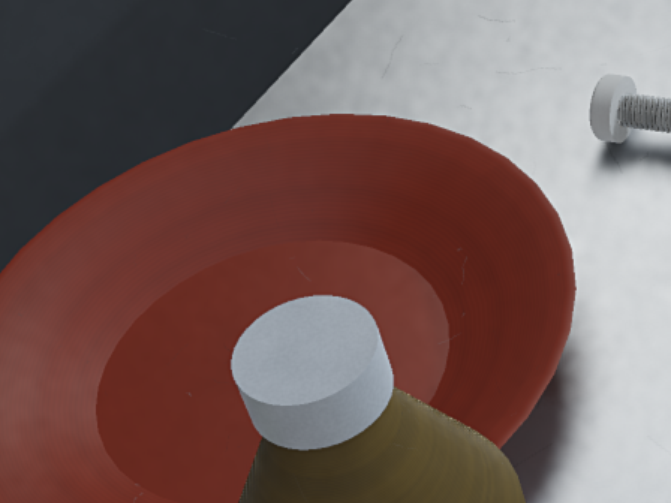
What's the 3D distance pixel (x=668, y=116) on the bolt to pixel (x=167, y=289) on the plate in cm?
17.8 cm.
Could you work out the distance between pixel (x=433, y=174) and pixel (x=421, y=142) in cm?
1.4 cm.
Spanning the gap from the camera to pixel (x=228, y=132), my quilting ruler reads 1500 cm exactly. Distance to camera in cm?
1500 cm can't be right. It looks like about 76 cm.
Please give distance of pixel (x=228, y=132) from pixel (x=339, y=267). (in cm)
7.1 cm.
